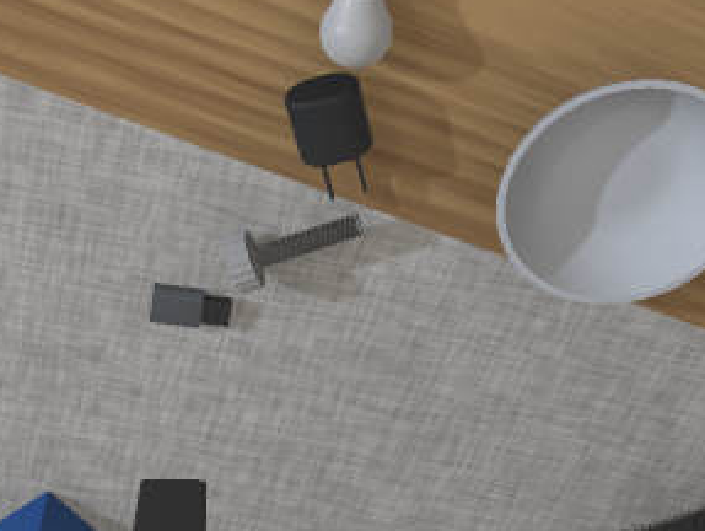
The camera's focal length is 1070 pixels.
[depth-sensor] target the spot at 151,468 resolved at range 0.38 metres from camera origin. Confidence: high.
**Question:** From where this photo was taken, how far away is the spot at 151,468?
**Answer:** 0.38 metres

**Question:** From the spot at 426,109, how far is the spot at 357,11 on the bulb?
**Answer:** roughly 0.045 metres

